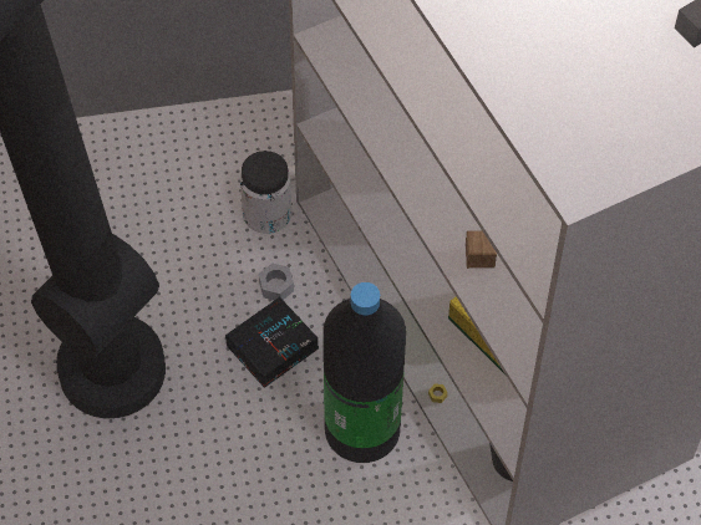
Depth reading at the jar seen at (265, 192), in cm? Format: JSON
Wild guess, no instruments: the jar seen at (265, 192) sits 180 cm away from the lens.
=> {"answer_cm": 225}
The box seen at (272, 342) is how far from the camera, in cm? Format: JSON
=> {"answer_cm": 223}
